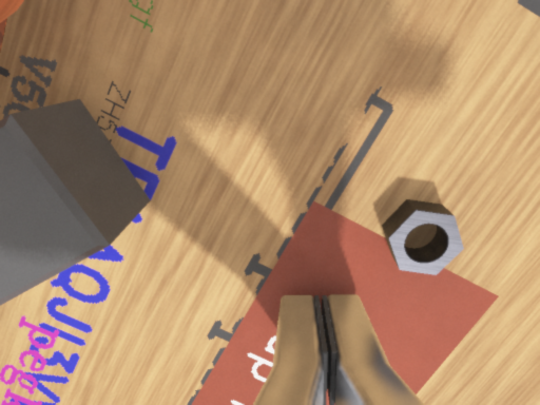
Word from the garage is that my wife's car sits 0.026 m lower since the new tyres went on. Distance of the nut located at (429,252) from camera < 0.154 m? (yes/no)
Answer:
Yes.
